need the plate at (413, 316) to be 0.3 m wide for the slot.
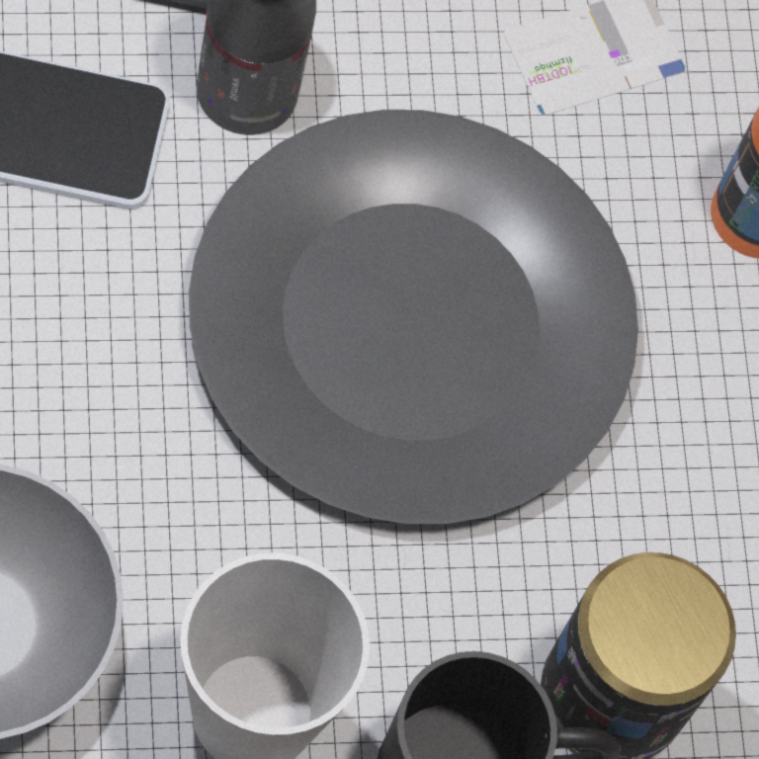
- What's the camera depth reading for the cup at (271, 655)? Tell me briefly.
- Roughly 1.52 m.
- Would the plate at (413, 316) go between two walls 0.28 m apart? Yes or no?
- Yes
